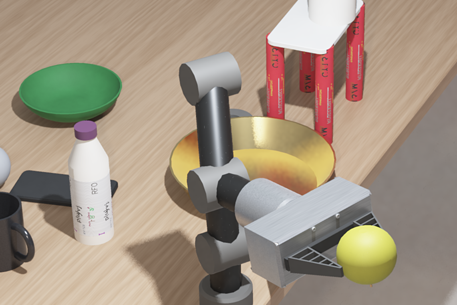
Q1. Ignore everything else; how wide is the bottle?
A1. ~0.05 m

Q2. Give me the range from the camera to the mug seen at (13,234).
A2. ~2.08 m

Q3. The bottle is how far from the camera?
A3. ~2.1 m

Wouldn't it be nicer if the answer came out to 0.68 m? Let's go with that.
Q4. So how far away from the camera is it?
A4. ~2.1 m

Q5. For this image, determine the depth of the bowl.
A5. ~2.49 m

